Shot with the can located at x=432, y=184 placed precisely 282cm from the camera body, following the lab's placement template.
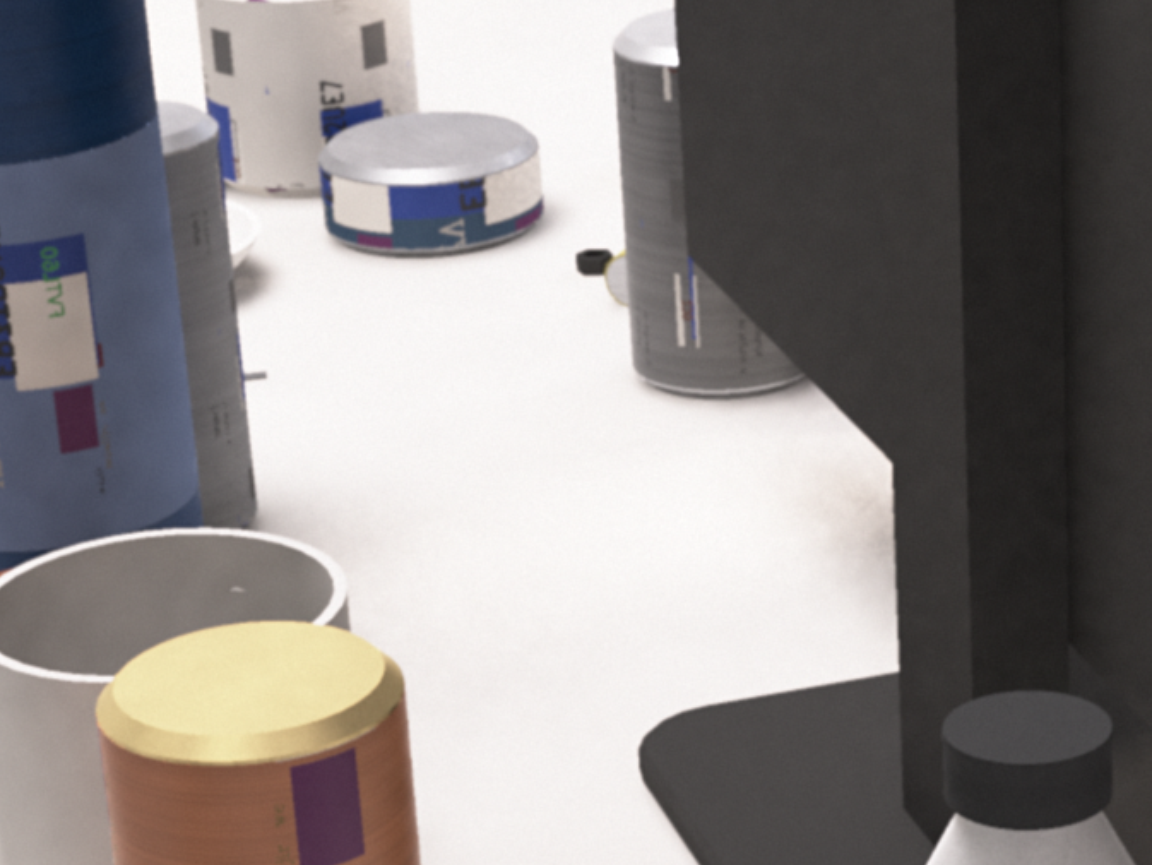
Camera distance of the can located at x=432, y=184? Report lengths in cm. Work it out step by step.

Depth = 282.0 cm (given)
There's nothing to calculate: the depth is 282.0 cm.
